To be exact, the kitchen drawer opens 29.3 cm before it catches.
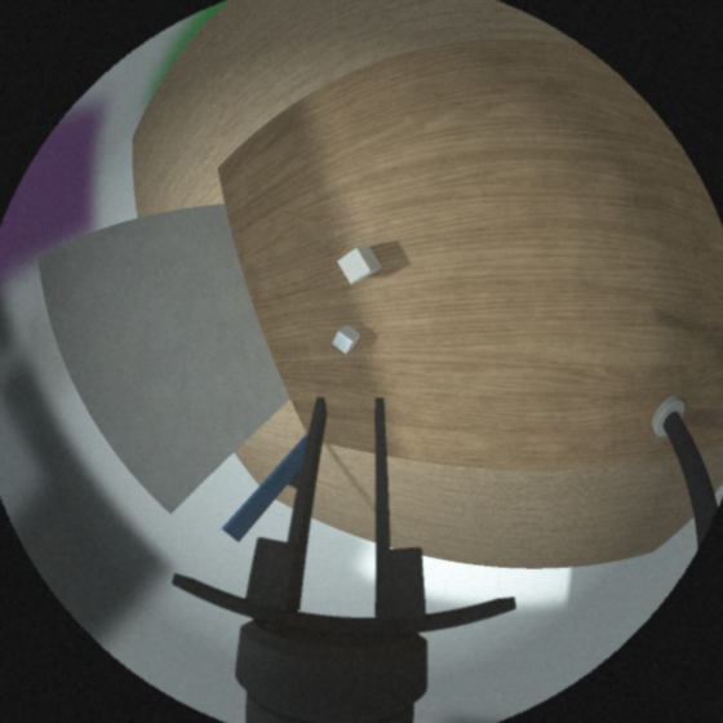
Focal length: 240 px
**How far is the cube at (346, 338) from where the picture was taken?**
Approximately 41.2 cm.

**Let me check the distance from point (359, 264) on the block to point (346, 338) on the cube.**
The distance is about 13.6 cm.

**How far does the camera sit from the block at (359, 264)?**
It's about 32.4 cm away.

